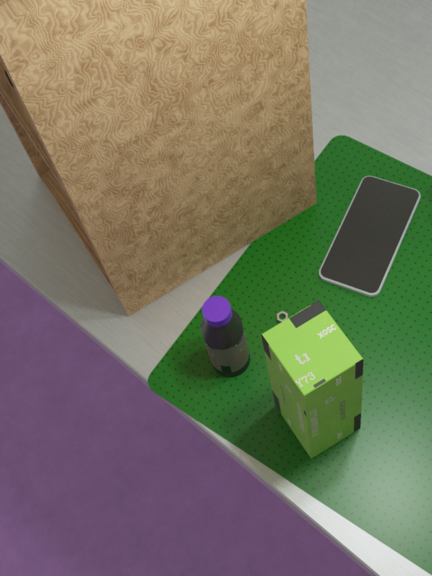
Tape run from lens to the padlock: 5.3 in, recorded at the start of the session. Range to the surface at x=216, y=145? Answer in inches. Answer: around 36 in
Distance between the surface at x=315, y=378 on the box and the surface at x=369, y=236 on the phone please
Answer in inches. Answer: around 12.7 in
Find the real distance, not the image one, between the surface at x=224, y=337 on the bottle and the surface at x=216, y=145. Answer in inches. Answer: around 7.9 in
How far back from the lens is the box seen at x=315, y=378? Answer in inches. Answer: around 31.7 in
